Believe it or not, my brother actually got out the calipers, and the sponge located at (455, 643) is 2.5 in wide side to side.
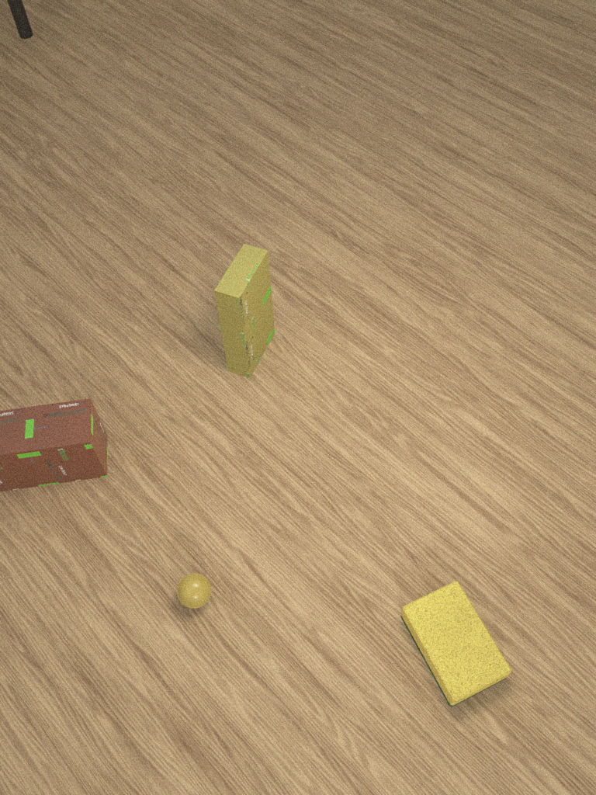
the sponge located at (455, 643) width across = 2.5 in
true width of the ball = 1.2 in
